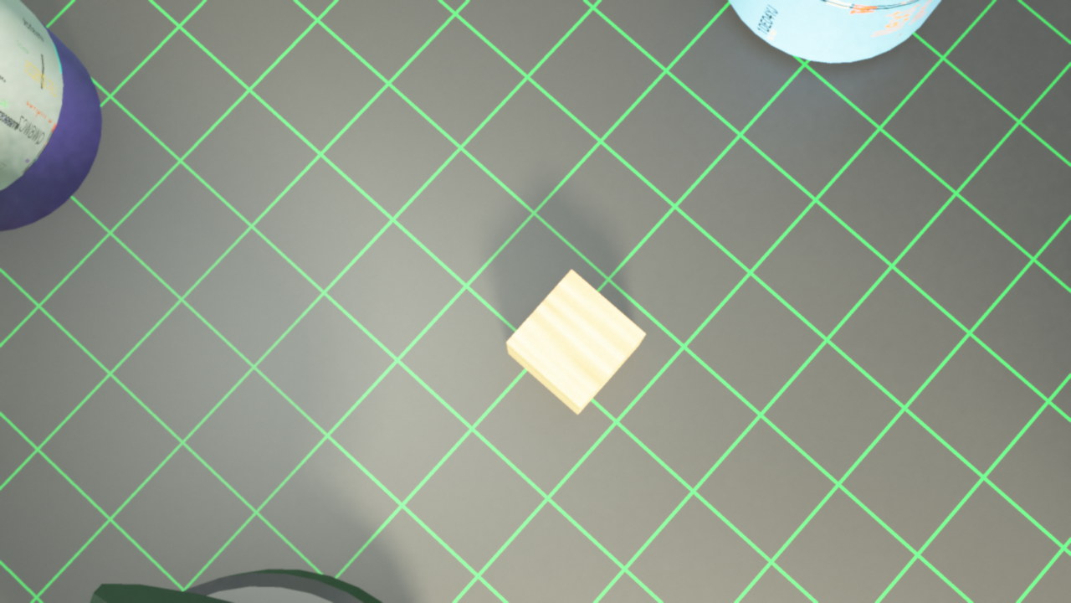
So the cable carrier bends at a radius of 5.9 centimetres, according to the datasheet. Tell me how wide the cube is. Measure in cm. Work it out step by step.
Distance from the camera ≈ 43.3 cm
Endpoints: (537, 308), (612, 374)
Size in pixels = √((612 − 537)² + (374 − 308)²) = 100 px
Focal length ≈ 1340 px
True size = distance from the camera × size in pixels / focal length = 43.3 × 100 / 1340 = 3.2 cm
